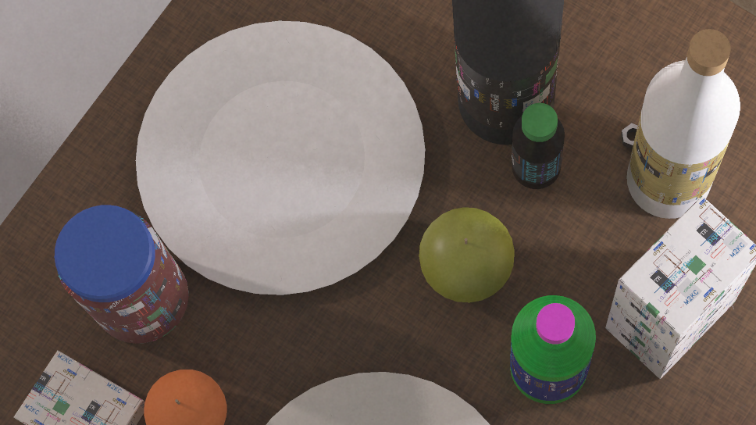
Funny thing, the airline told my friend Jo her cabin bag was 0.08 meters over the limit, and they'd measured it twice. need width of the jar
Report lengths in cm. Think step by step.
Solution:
Distance ≈ 135.9 cm
Edges: (84, 309), (159, 238)
Span in pixels = √((159 - 84)² + (309 - 238)²) = 103 px
Focal length ≈ 1690 px
Actual span = distance × span in pixels / focal length = 135.9 × 103 / 1690 = 8.3 cm
